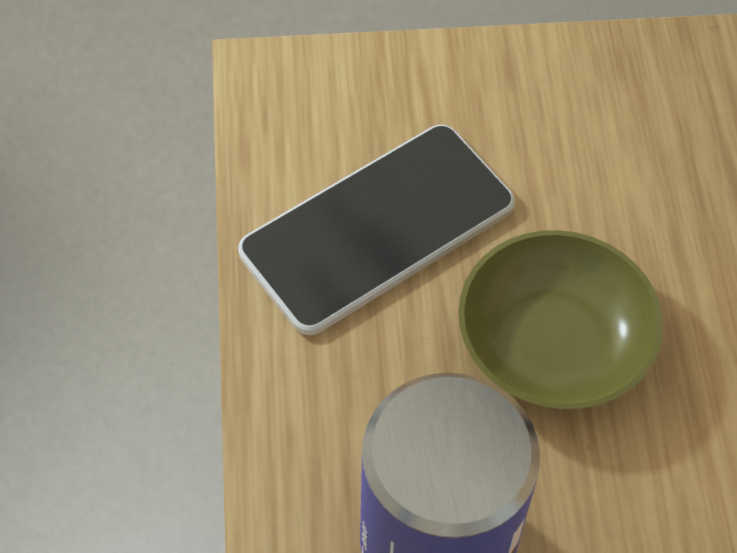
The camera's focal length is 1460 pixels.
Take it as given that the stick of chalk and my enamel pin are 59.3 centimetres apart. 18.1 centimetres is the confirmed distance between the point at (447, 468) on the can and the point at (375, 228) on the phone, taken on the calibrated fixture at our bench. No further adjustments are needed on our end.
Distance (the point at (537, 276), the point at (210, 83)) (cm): 106.1
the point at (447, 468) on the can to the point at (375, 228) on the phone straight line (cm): 18.1
